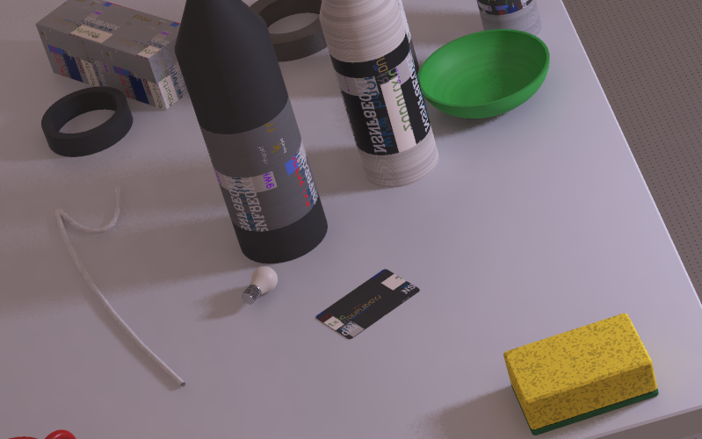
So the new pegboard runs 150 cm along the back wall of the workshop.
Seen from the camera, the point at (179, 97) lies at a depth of 255 cm.
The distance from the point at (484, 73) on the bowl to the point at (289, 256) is 32 cm.
